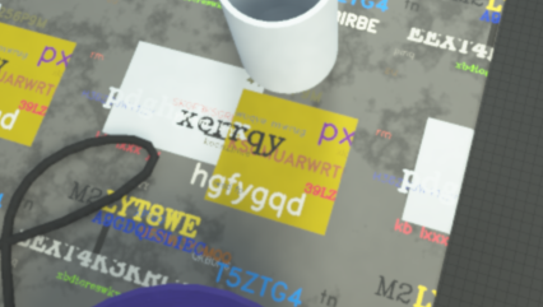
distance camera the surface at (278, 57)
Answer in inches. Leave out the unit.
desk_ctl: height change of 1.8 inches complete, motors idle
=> 14.2
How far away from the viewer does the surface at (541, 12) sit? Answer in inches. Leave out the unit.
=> 46.1
